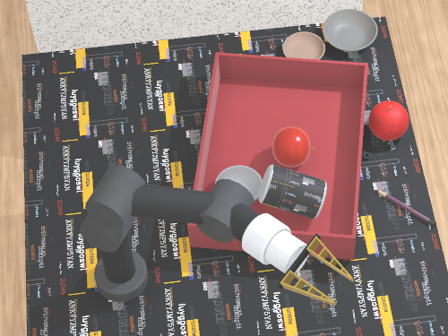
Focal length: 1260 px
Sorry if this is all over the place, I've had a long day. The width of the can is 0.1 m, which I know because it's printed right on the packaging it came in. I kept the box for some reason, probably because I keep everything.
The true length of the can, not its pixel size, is 0.16 m.
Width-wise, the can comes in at 0.1 m.
